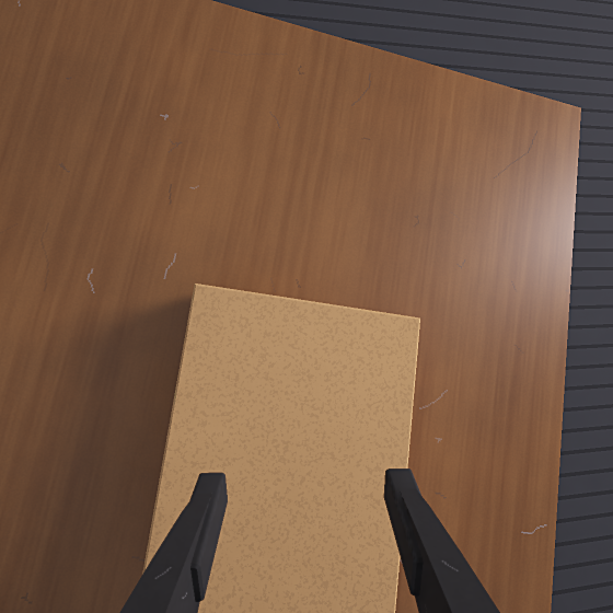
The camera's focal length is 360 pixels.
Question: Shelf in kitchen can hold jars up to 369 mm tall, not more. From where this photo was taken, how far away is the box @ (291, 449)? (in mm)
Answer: 123 mm.

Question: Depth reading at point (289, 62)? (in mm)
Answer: The depth is 166 mm.

